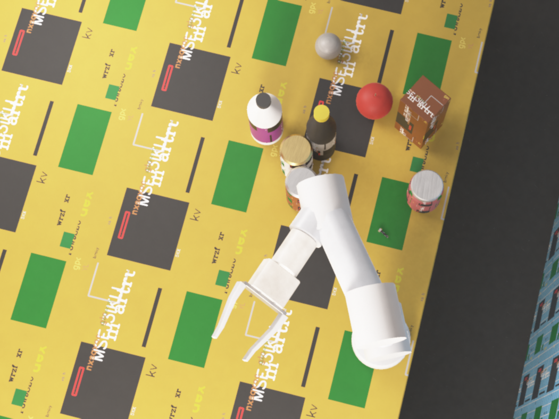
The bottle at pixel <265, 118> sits 2.4 metres from the camera.
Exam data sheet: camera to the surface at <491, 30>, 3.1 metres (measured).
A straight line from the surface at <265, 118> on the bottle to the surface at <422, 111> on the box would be 0.3 metres long.
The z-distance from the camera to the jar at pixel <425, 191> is 2.3 metres.
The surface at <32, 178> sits 2.4 metres from the camera.
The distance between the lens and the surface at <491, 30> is 3.1 metres.
